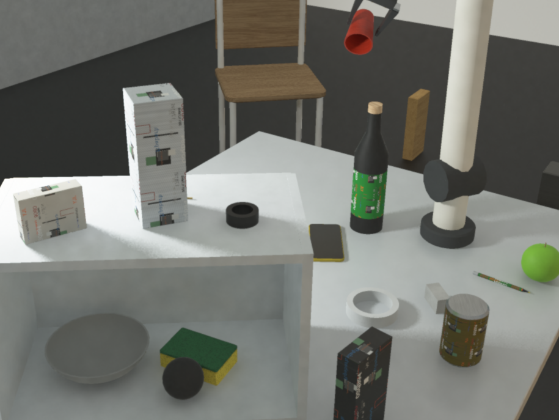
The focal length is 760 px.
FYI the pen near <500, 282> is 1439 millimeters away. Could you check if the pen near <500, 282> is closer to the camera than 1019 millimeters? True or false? False.
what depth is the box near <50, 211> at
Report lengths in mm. 981
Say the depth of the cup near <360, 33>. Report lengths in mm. 1702
